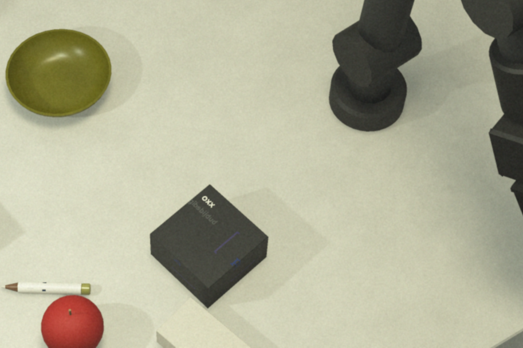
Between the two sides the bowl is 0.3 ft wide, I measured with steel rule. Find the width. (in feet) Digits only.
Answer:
0.3
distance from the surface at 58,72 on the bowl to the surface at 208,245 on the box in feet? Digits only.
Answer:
0.8
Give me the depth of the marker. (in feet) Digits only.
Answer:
3.6
